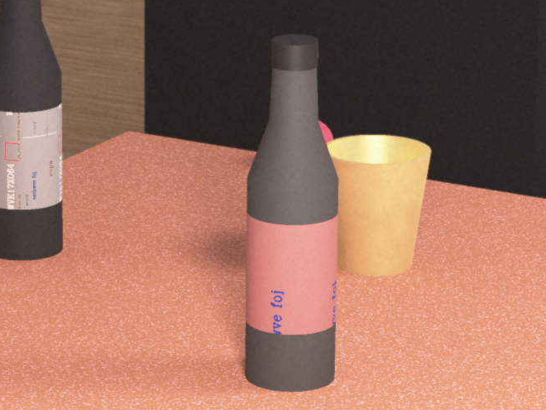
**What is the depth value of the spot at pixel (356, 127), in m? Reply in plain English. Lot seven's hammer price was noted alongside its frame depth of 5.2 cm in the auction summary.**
Looks like 4.68 m.

